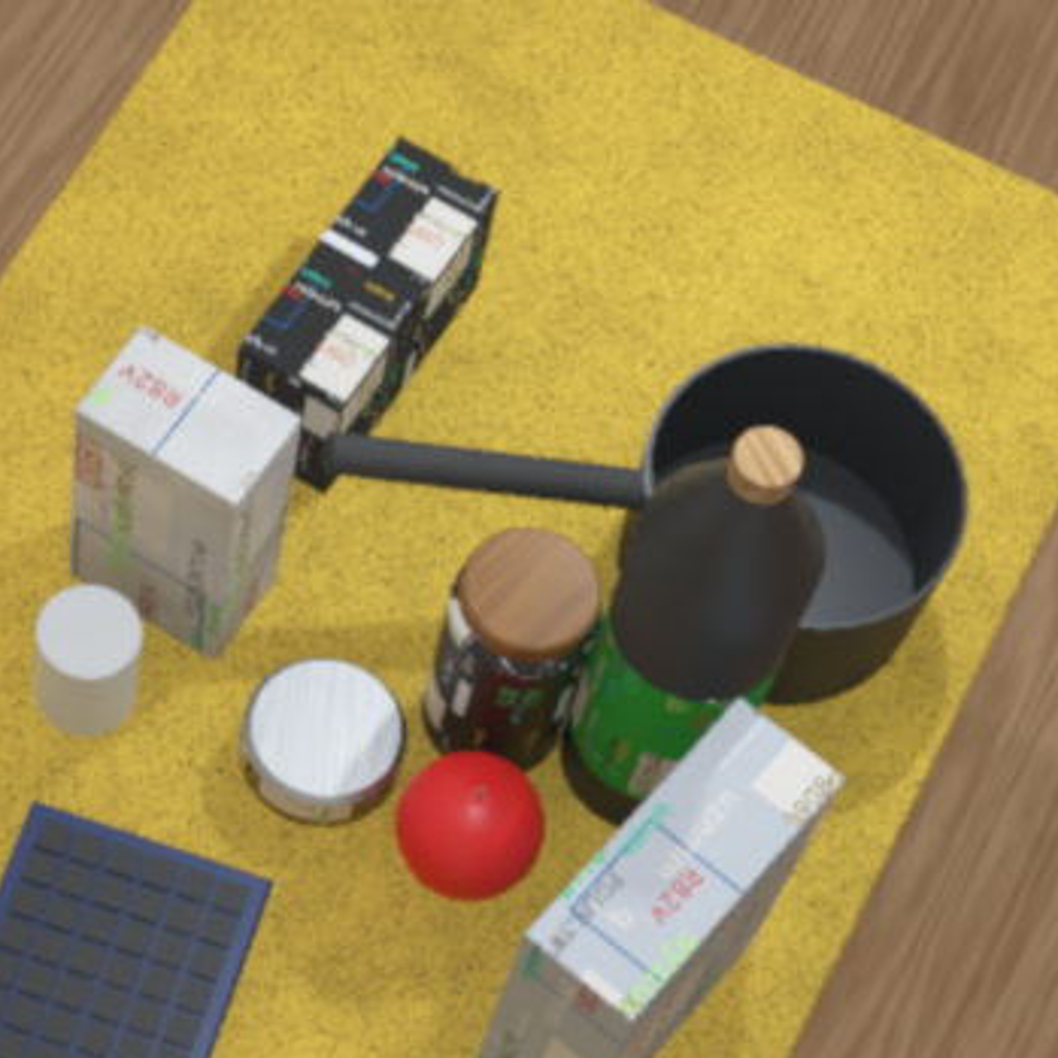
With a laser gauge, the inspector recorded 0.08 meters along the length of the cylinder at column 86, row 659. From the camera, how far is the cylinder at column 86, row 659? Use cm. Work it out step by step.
True size = 8.0 cm (your figure)
Endpoints: (89, 586), (89, 735)
Apparent size = 735 − 586 = 149 px
Focal length ≈ 3190 px
Depth = focal length × true size ÷ apparent size = 3190 × 8.0 ÷ 149 = 171.3 cm
